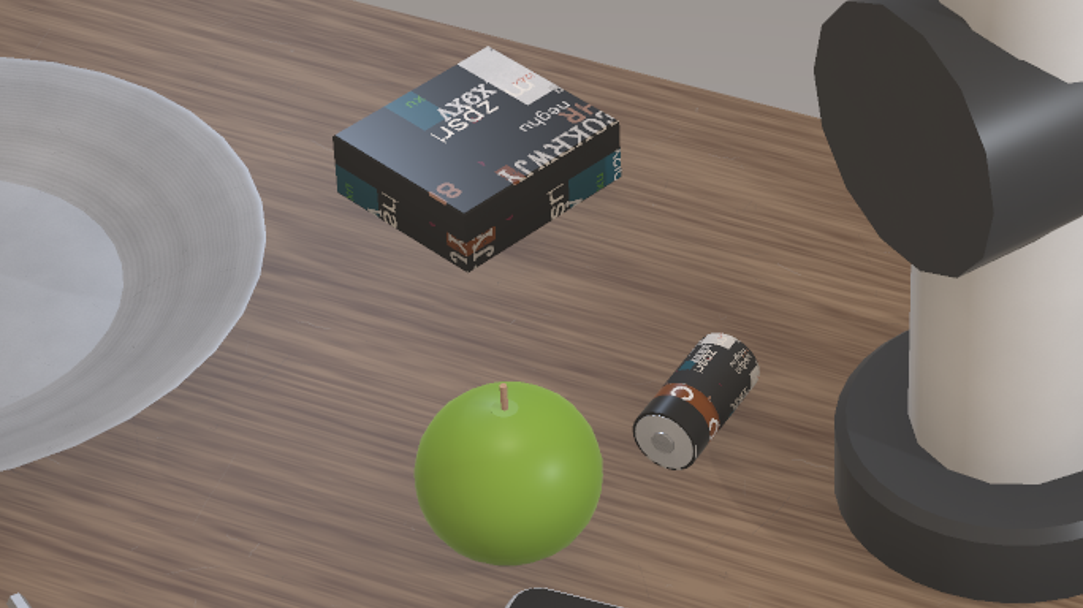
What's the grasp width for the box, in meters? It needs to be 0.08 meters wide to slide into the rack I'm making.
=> 0.09 meters
